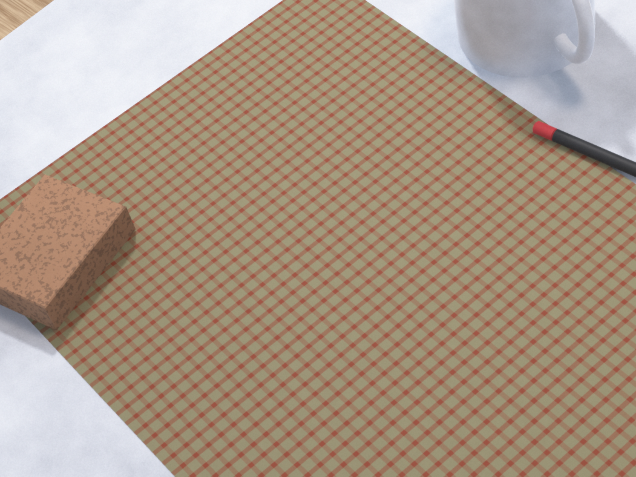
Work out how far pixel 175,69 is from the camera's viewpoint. 99.2cm
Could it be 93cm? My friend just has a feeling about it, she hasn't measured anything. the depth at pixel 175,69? 99.2cm
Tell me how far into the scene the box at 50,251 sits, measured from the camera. 87.6cm
